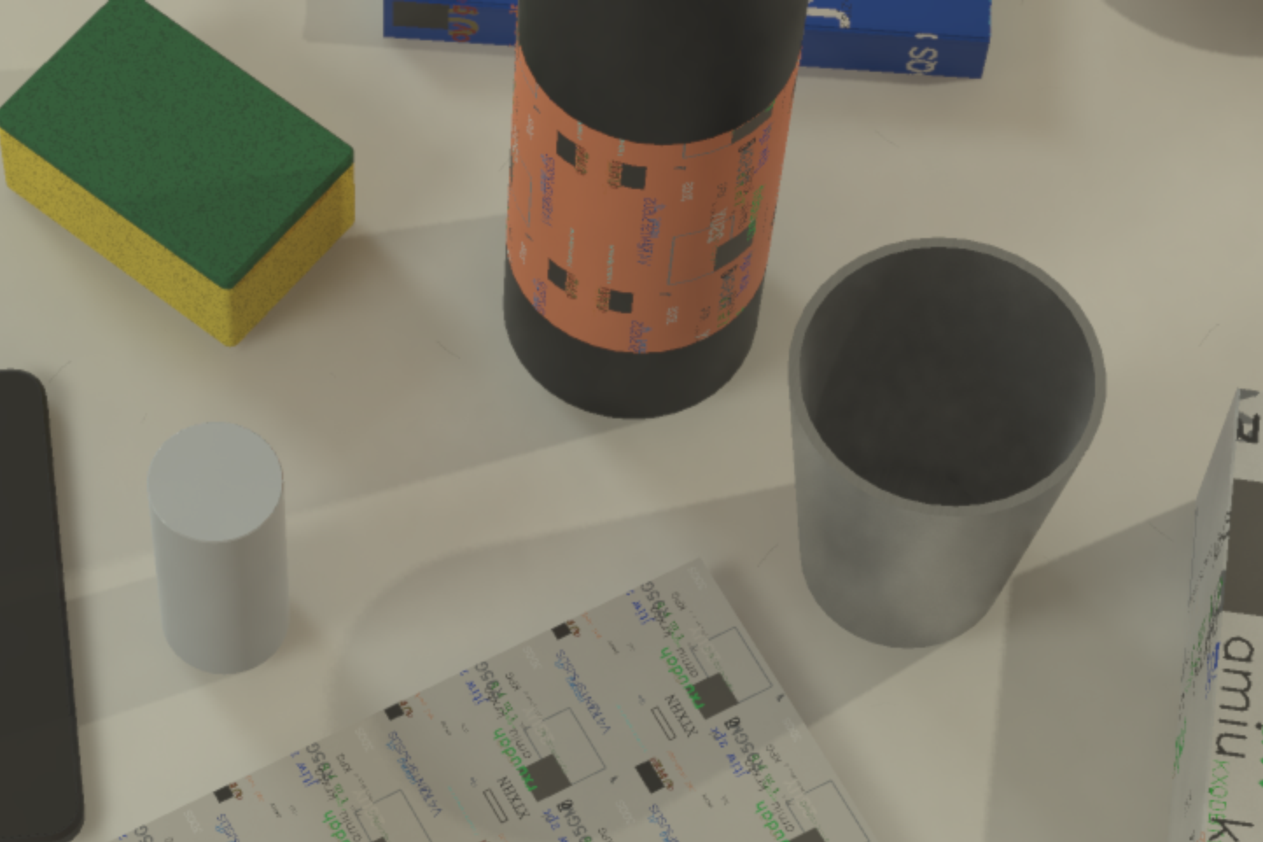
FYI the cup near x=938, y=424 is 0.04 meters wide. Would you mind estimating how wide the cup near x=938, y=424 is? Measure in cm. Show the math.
Actual size = 4.0 cm (from the question)
No estimate is needed, so the answer is 4.0 cm.
